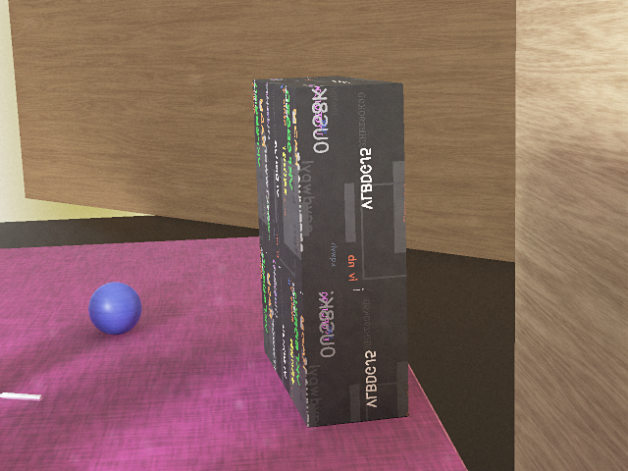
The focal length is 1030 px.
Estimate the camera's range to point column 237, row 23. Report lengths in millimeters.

4470

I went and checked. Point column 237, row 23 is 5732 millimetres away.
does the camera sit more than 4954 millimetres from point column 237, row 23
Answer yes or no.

yes

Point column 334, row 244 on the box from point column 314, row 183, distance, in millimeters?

46

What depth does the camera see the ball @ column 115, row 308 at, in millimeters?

971

